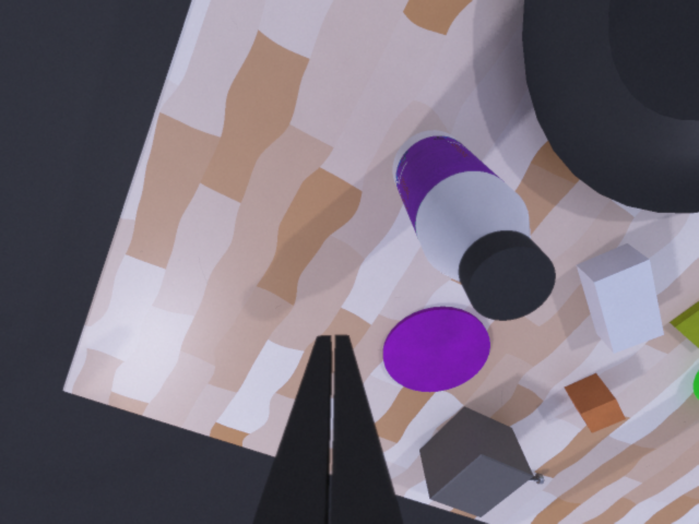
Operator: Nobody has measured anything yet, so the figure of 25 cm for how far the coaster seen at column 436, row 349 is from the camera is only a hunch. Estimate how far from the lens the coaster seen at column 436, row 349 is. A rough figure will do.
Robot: 33 cm
